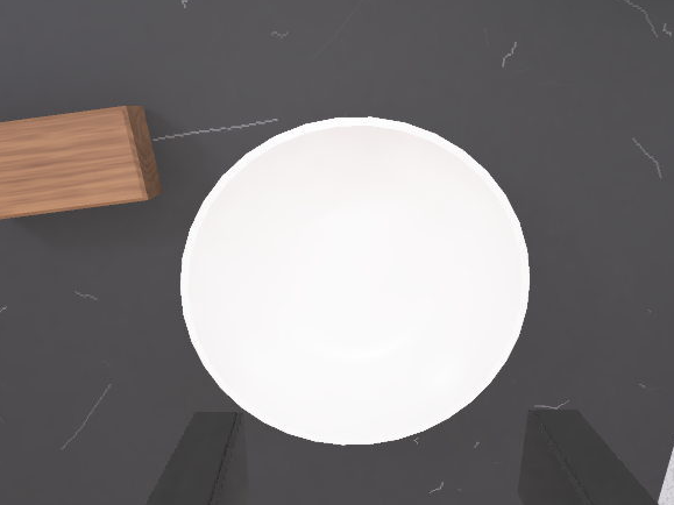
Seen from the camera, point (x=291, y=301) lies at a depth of 23cm.
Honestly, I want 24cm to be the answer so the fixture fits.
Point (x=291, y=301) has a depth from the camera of 23cm.
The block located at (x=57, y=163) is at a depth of 19cm.
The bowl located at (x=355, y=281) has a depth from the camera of 23cm.
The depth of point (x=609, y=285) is 23cm.
